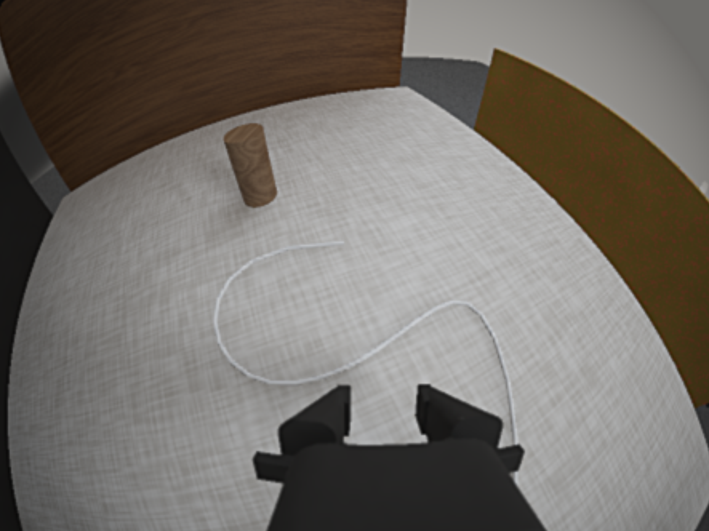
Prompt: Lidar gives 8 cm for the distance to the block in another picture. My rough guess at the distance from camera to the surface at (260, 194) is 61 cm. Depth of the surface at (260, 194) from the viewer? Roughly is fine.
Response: approximately 26 cm

